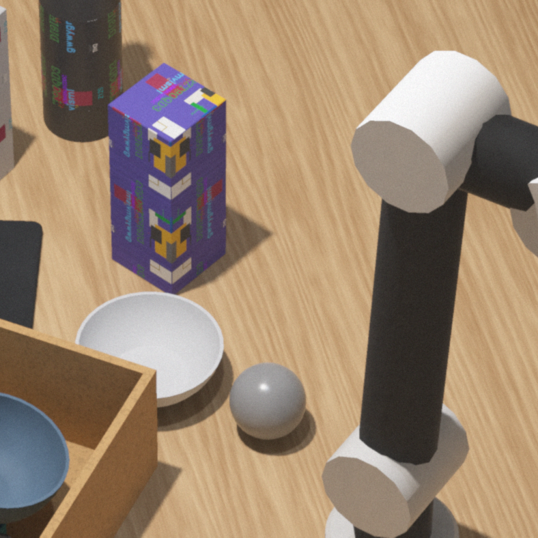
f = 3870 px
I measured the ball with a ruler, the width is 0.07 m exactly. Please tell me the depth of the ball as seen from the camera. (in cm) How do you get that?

Real span ≈ 7.0 cm (given)
Endpoints: (229, 401), (305, 401)
Span in pixels = 305 - 229 = 76 px
Distance from the camera = focal length * real span / span in pixels = 3870 * 7.0 / 76 = 356.4 cm
